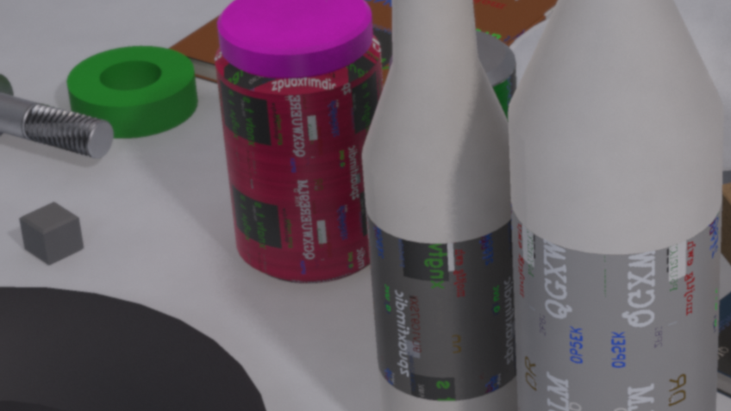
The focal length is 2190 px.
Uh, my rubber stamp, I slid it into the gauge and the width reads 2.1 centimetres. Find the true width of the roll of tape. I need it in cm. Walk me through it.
Depth ≈ 112.4 cm
Edge pixels: (70, 101), (195, 83)
Apparent size = √((195 − 70)² + (101 − 83)²) = 126 px
Actual size = depth × apparent size / focal length = 112.4 × 126 / 2190 = 6.5 cm
